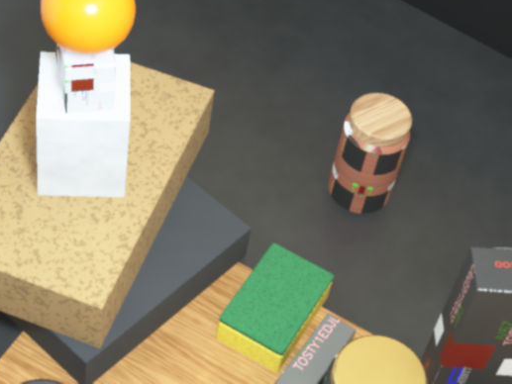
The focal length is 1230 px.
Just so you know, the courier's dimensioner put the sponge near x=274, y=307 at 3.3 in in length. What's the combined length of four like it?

It works out to 13.2 in.

